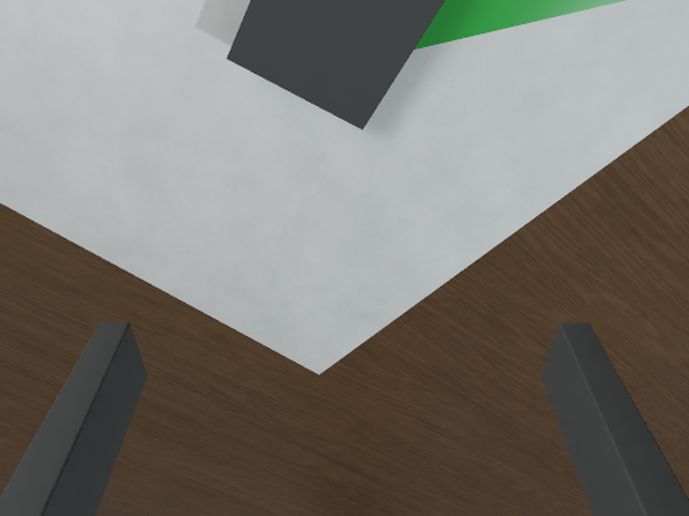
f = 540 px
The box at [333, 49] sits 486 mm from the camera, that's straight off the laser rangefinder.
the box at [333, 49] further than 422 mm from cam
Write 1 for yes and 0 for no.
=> 1
